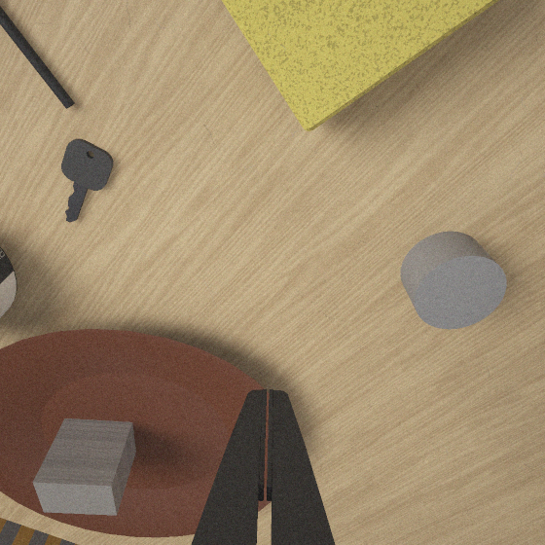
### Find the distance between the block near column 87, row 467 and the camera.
around 29.2 centimetres

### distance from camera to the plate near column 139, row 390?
around 30.7 centimetres

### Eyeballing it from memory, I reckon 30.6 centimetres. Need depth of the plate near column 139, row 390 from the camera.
around 30.7 centimetres

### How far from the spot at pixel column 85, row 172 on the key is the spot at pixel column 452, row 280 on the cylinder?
around 20.9 centimetres

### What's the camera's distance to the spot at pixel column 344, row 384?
around 31.2 centimetres

